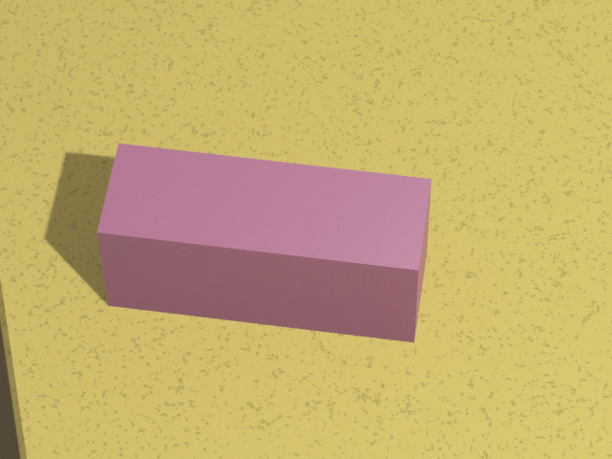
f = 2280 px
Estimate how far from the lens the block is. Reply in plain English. The range from the camera to the block is 0.68 m.
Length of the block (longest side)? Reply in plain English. The true length of the block, not its pixel size, is 0.099 m.
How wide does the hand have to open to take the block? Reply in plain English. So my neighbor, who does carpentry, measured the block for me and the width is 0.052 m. Width-wise, the block comes in at 0.052 m.
